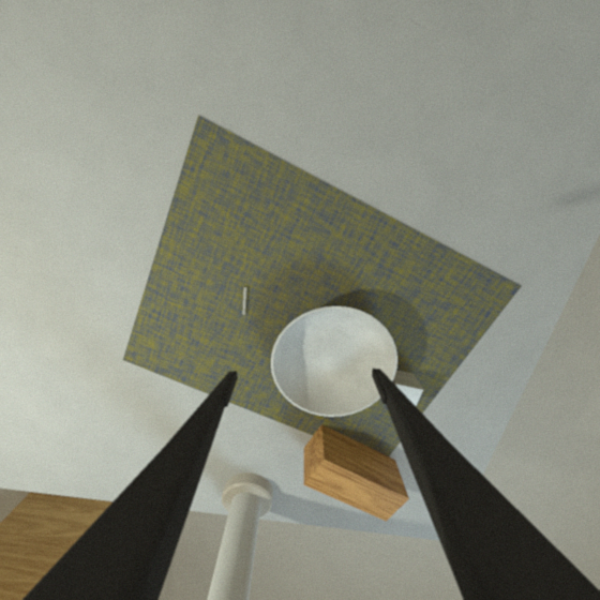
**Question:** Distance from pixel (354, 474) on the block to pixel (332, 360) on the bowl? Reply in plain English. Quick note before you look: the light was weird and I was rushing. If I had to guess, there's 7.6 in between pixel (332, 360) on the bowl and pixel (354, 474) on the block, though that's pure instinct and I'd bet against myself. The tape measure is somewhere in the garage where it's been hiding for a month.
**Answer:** It's about 6.4 in.

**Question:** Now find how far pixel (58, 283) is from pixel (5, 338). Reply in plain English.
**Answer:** Estimated: 5.3 in.

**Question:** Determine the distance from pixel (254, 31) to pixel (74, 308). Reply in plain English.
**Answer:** About 16.4 in.

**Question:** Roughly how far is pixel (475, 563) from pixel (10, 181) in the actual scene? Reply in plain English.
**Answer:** ~20.8 in

